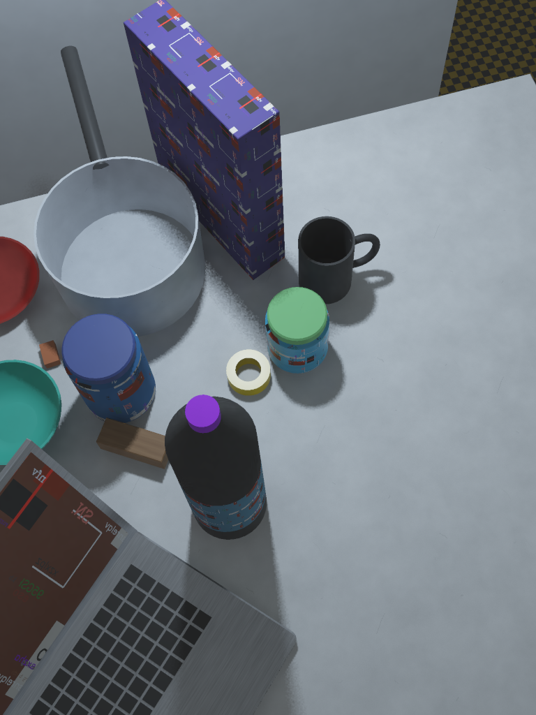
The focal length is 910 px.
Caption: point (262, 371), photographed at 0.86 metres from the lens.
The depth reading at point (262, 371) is 0.86 metres.
